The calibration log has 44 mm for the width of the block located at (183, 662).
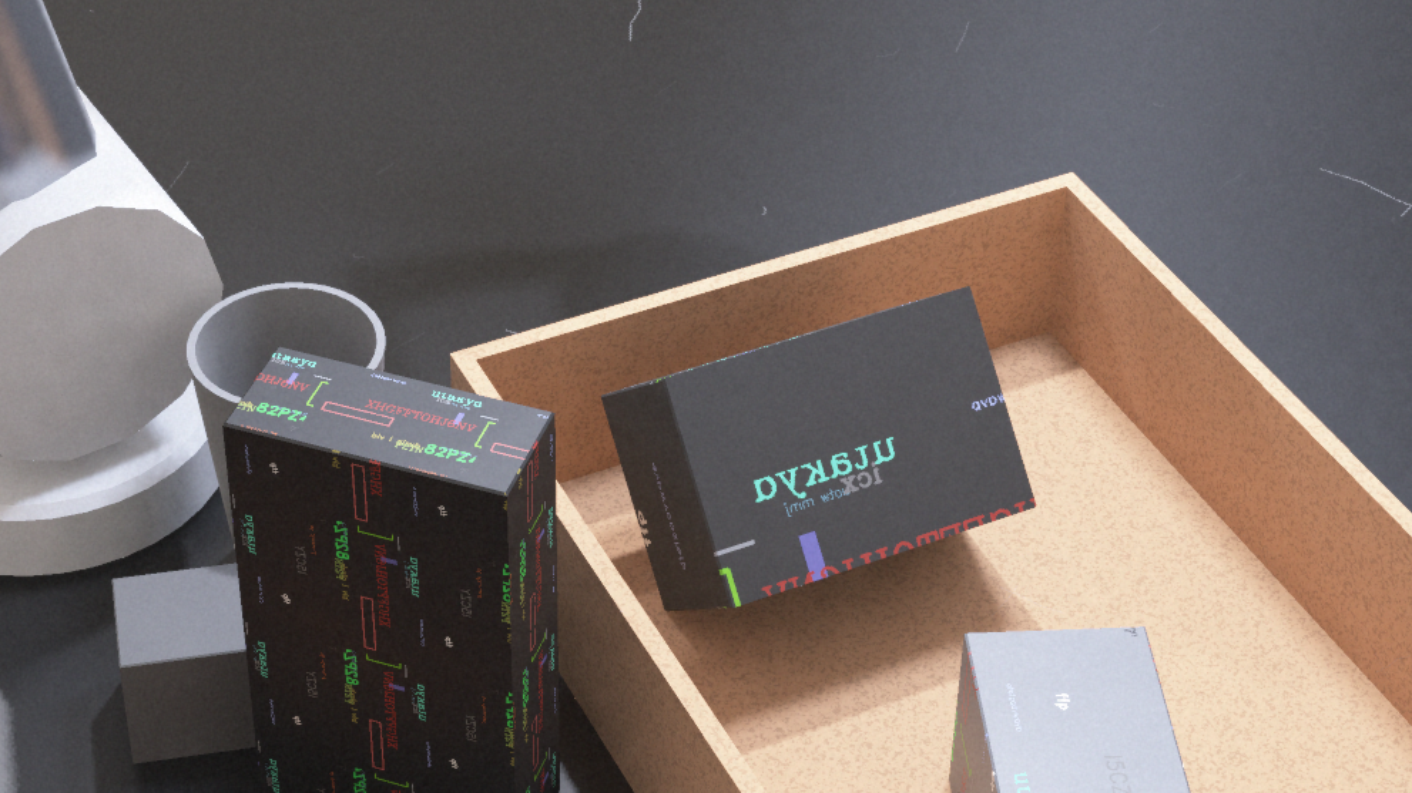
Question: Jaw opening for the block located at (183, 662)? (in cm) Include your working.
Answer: Actual size ≈ 4.4 cm (from the question)
Answer: 4.4 cm
